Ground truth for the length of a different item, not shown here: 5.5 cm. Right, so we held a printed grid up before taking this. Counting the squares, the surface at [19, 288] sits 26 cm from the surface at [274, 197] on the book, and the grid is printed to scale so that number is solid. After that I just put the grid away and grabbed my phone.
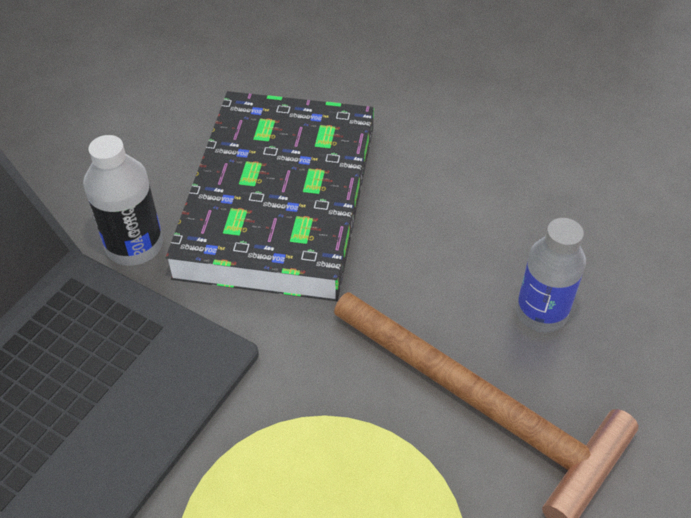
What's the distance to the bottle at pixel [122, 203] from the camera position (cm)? 82.3 cm
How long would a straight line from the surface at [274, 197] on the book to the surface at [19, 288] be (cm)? 26 cm
